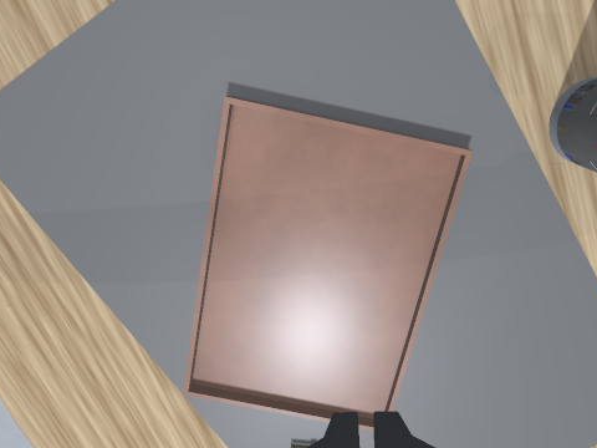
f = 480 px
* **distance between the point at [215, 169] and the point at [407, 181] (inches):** 6.1
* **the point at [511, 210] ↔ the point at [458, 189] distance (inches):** 2.2
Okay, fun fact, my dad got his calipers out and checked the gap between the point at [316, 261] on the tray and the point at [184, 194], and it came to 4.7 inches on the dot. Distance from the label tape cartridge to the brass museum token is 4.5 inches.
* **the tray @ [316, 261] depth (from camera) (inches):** 15.5
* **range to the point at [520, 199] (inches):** 14.4
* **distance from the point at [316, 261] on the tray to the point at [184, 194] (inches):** 4.7
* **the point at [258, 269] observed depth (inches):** 15.8
